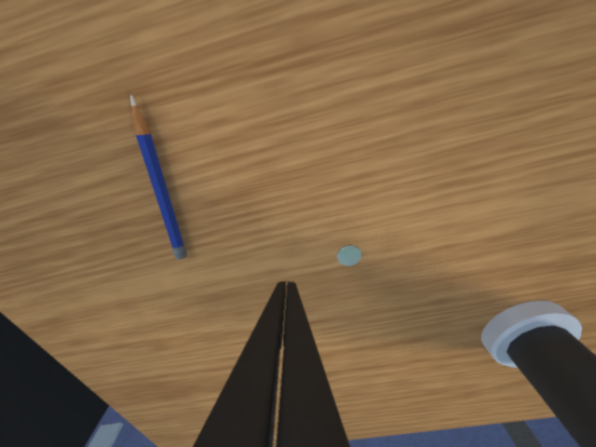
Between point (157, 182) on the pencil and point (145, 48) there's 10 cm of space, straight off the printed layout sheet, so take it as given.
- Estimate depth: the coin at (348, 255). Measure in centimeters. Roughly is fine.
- 26 cm
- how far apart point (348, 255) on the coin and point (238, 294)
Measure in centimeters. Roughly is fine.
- 14 cm
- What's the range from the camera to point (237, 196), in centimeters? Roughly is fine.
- 23 cm
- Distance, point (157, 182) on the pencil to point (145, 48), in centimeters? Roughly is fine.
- 10 cm
